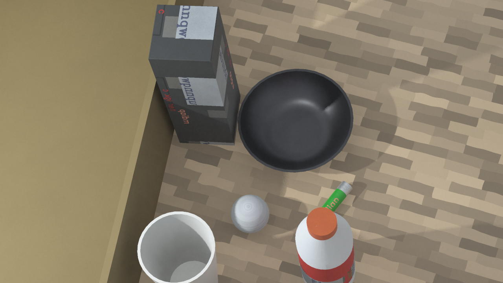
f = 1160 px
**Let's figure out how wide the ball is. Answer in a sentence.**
The true width of the ball is 4.2 cm.

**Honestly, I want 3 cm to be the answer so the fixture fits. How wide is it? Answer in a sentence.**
The width across the ball works out to 4.2 cm.

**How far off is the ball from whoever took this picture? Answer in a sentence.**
The distance between the lens and the ball is 126.3 cm.

